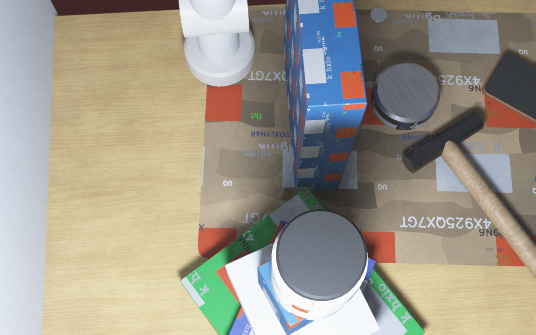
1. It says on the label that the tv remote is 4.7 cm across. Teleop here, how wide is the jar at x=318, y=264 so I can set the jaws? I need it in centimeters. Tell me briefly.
Around 7.3 cm, I'd say.
